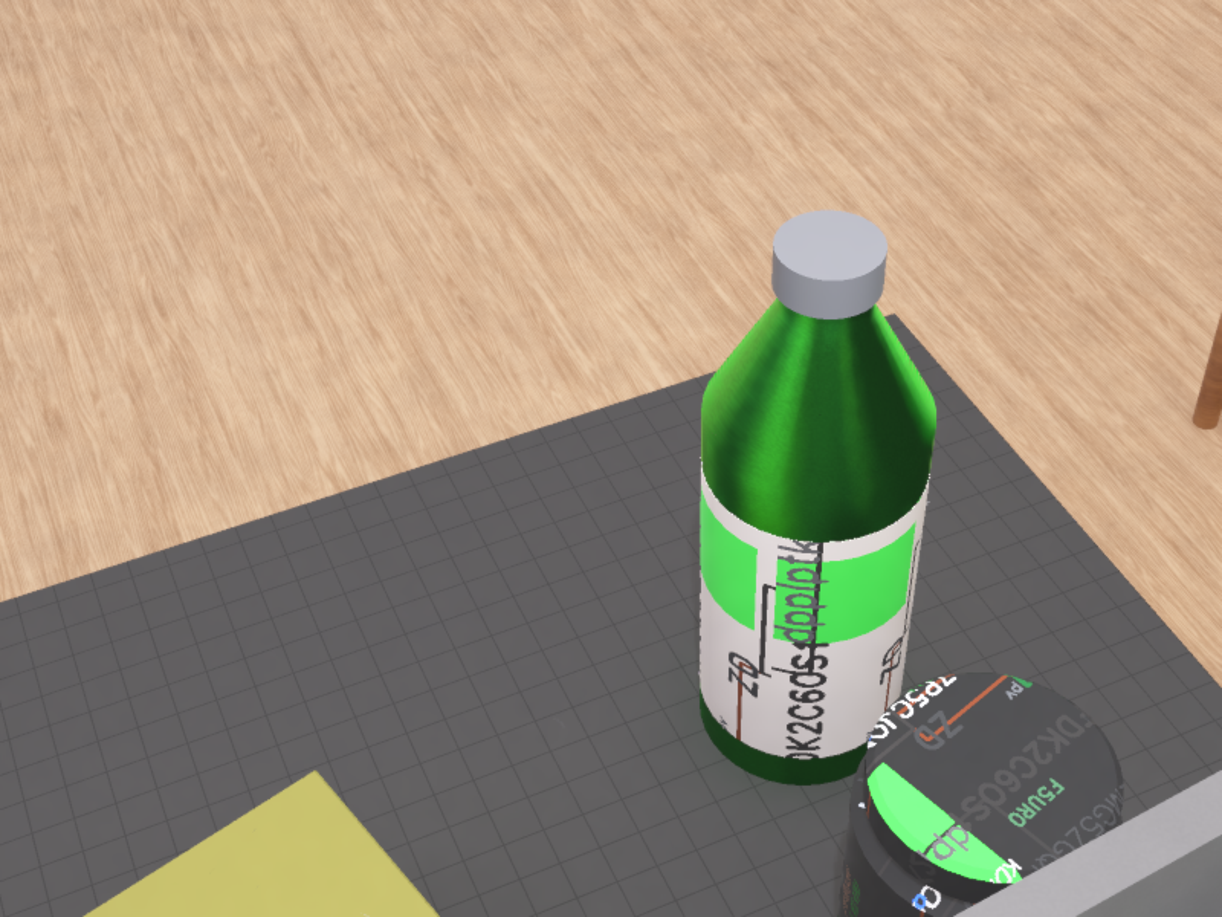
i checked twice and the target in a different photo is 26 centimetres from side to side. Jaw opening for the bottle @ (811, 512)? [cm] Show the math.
Distance ~ 51.7 cm
Edge pixels: (702, 496), (926, 499)
Size in pixels = sqrt((926 - 702)**2 + (499 - 496)**2) = 224 px
Focal length ~ 1790 px
Actual size = distance * size in pixels / focal length = 51.7 * 224 / 1790 = 6.5 cm
